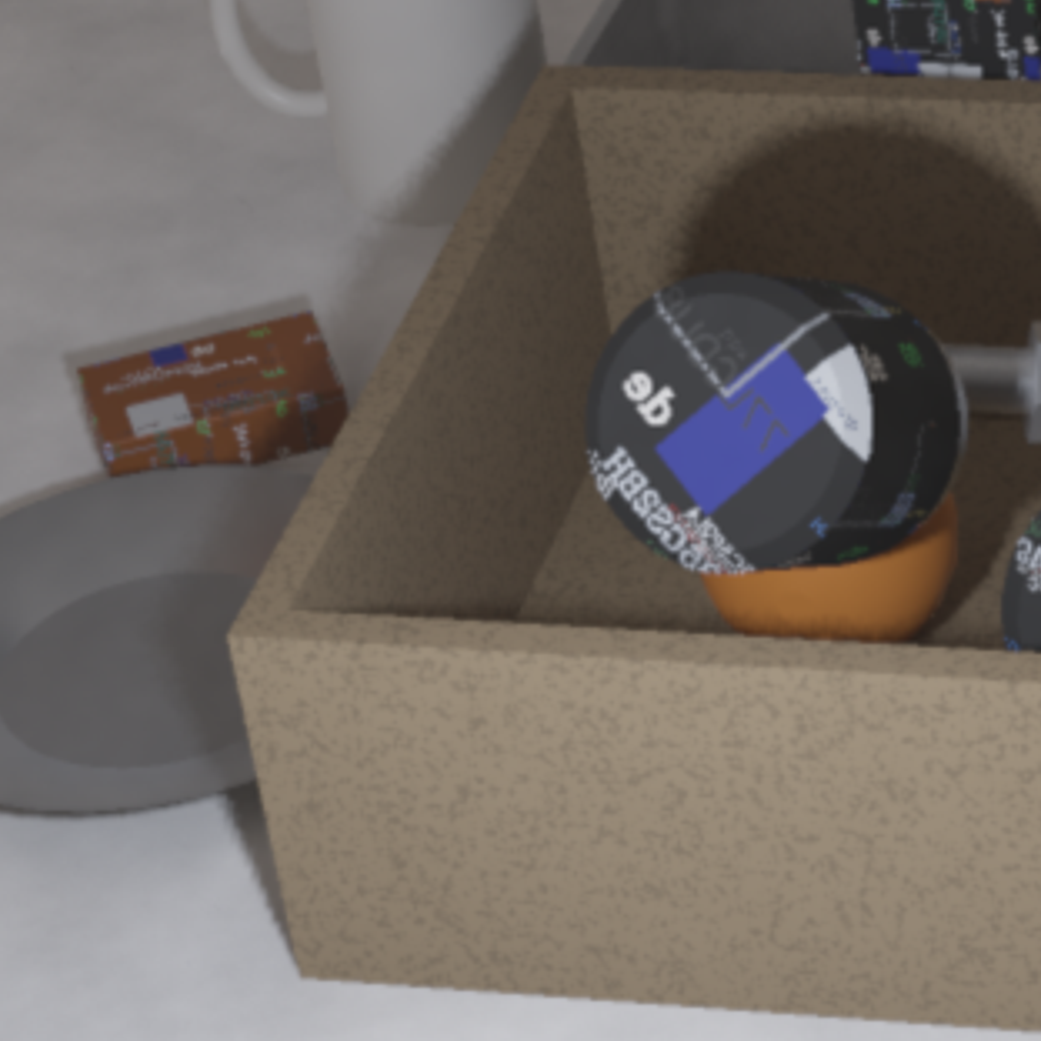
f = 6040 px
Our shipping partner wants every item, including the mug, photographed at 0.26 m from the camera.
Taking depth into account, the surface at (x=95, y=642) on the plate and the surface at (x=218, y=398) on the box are 0.11 m apart.
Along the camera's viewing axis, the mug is 1.98 m out.
